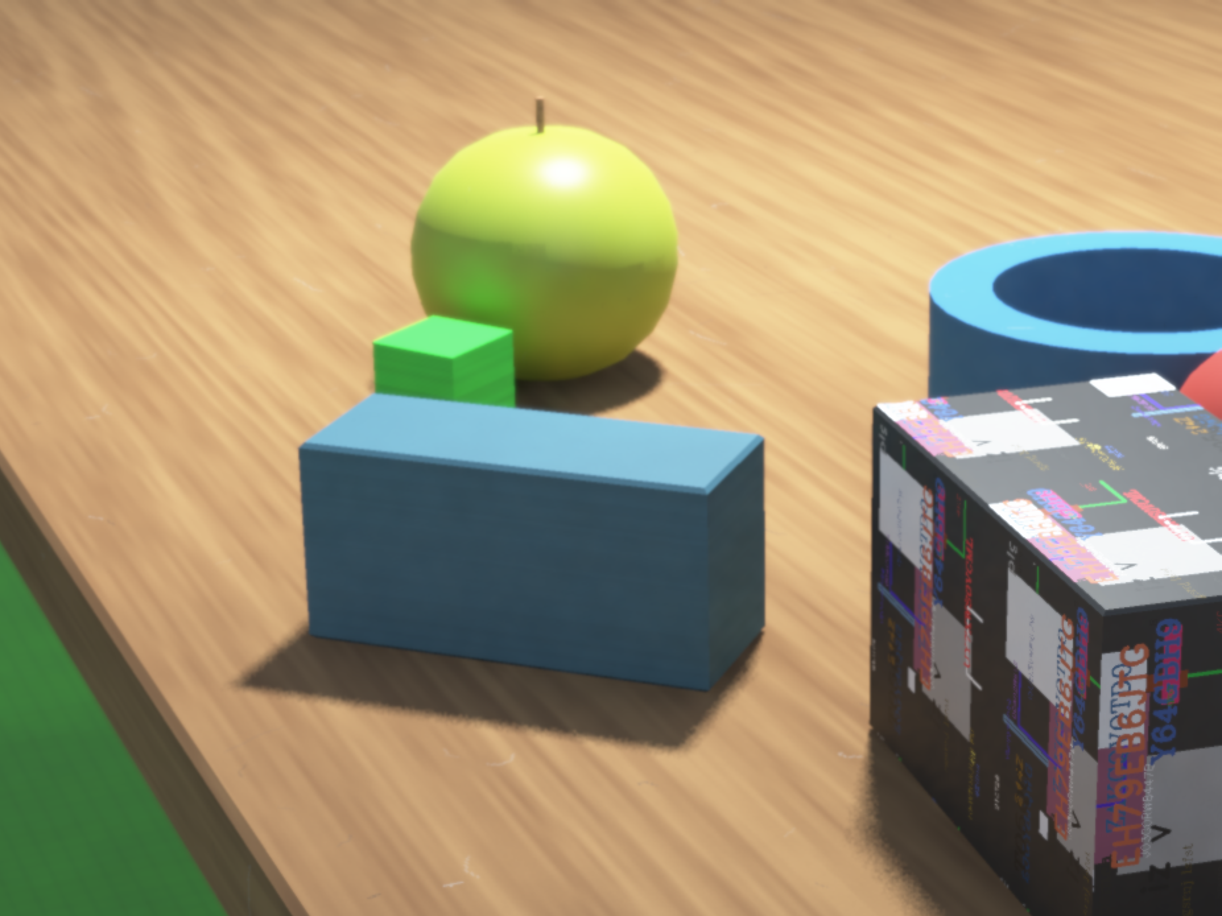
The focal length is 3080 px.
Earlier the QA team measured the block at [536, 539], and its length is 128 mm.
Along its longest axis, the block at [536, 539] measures 128 mm.
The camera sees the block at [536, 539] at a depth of 825 mm.
